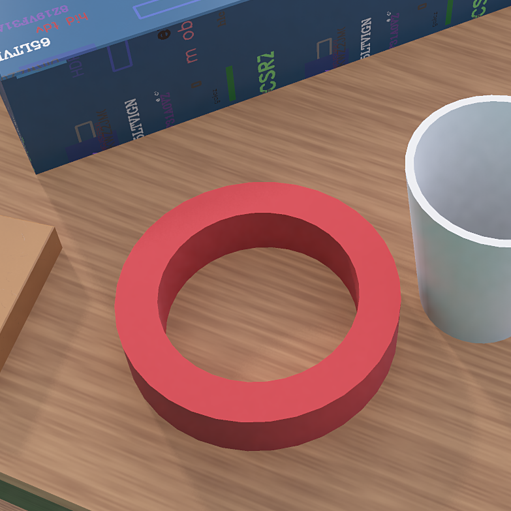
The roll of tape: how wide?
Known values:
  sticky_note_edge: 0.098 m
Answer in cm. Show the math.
Distance ~ 38.6 cm
Opposite edges: (125, 355), (398, 275)
Span in pixels = sqrt((398 - 125)**2 + (355 - 275)**2) = 284 px
Focal length ~ 1040 px
Actual span = distance * span in pixels / focal length = 38.6 * 284 / 1040 = 10.5 cm
